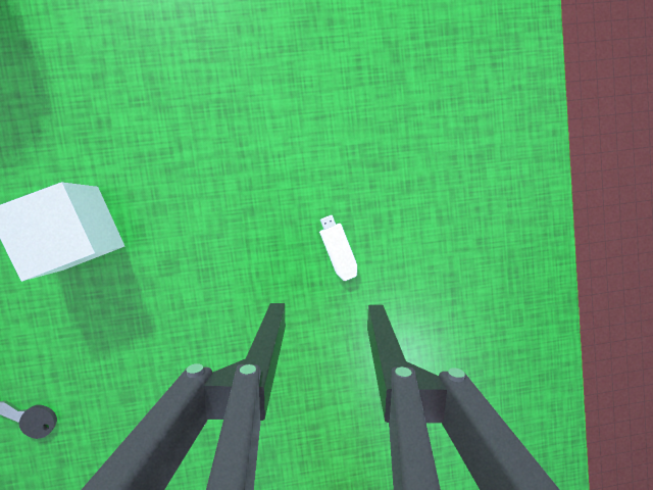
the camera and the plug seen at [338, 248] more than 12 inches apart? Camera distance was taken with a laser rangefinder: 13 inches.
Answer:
Yes.
